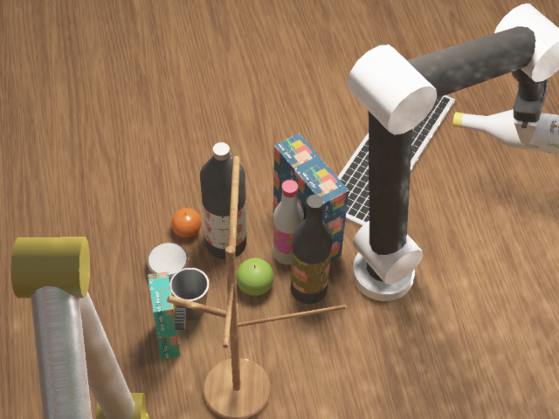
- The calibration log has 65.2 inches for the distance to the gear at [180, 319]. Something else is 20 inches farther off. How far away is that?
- 85.2 inches
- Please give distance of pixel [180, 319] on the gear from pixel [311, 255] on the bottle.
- 12.7 inches
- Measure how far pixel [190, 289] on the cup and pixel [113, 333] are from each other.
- 6.9 inches
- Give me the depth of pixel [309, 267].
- 74.7 inches
